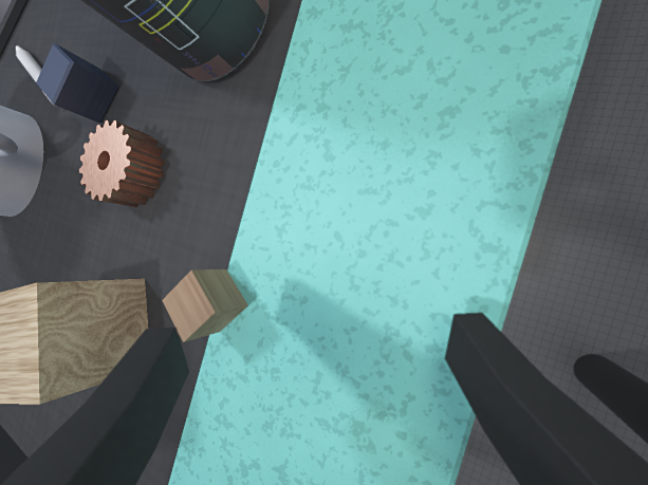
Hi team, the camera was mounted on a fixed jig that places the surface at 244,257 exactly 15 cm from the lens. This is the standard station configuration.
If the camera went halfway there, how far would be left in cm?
7.5

